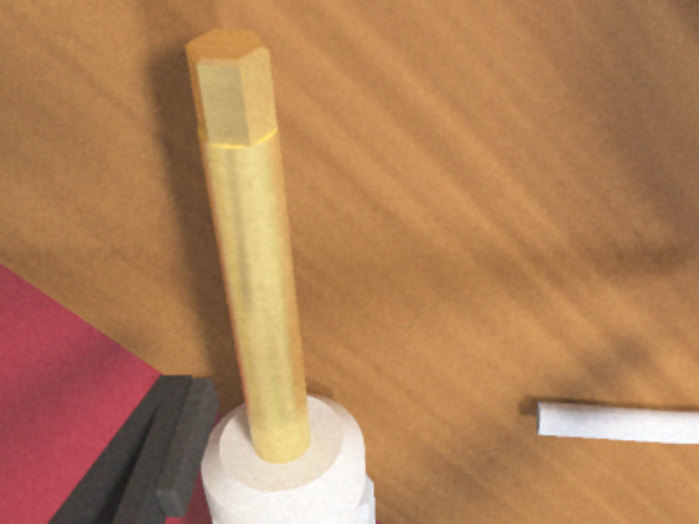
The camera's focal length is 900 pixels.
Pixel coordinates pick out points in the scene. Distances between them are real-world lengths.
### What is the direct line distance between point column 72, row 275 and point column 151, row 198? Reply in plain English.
A string stretched from point column 72, row 275 to point column 151, row 198 would measure 21 millimeters.

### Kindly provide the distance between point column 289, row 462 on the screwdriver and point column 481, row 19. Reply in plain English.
The straight-line distance between point column 289, row 462 on the screwdriver and point column 481, row 19 is 70 millimeters.

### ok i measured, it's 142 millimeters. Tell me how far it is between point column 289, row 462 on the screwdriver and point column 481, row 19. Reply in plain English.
Going straight from point column 289, row 462 on the screwdriver to point column 481, row 19 covers 142 millimeters.

